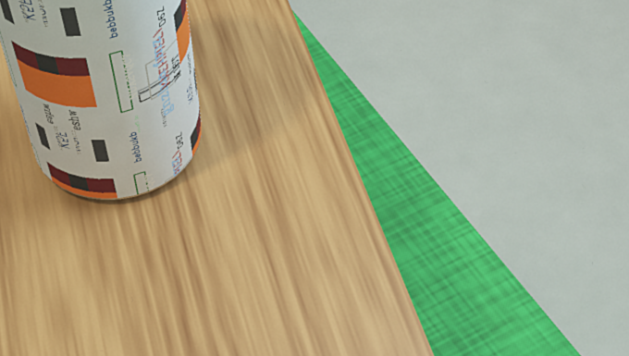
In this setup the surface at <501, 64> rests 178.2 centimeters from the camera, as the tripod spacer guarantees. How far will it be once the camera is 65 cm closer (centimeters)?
113.2 cm

